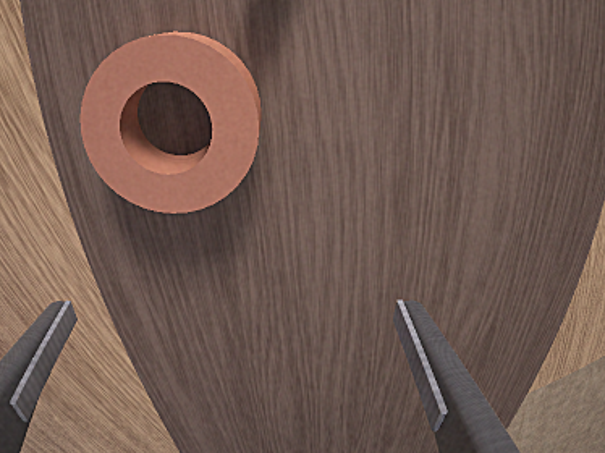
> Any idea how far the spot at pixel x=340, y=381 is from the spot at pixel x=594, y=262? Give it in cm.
16.4
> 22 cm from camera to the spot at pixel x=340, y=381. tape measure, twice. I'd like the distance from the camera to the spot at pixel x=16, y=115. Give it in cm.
13.2
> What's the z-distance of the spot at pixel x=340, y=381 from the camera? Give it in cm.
22
